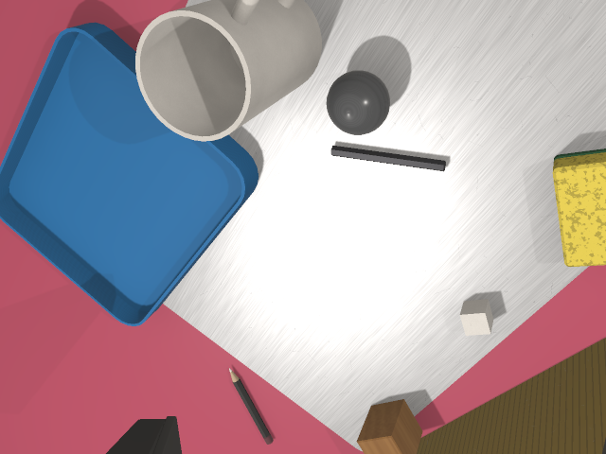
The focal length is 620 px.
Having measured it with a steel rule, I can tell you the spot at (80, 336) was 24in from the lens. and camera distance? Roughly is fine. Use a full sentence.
In camera coordinates, the spot at (80, 336) has a depth of 24in.
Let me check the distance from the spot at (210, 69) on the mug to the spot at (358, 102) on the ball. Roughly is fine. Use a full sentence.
The segment joining the spot at (210, 69) on the mug and the spot at (358, 102) on the ball has a length of 4in.
